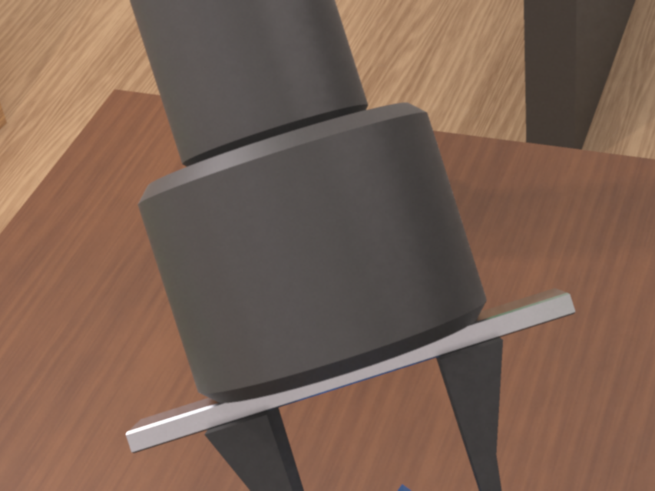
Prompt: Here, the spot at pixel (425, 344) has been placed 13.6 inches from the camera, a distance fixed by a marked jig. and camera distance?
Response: 13.6 inches.

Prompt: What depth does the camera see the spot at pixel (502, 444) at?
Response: 28.1 inches.

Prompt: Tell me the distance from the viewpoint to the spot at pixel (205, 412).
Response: 14.4 inches.

